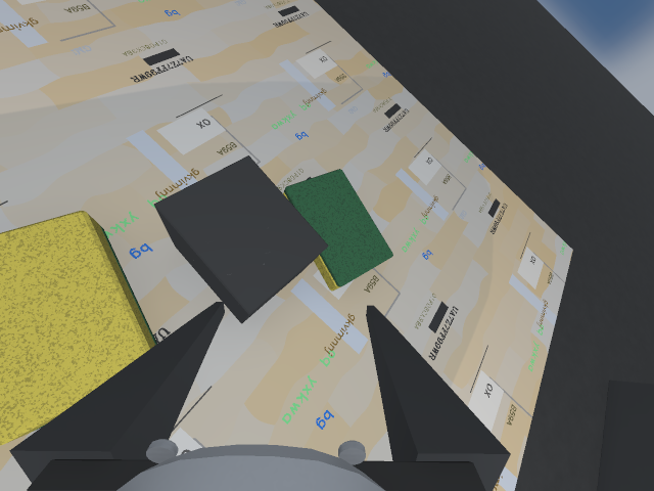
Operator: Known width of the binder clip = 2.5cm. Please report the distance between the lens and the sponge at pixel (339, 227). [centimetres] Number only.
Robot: 22.6
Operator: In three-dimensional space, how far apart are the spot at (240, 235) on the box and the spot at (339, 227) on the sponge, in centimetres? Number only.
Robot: 9.8
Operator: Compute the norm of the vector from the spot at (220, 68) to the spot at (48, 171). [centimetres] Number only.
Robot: 17.5
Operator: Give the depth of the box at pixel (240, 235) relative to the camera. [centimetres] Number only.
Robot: 14.9
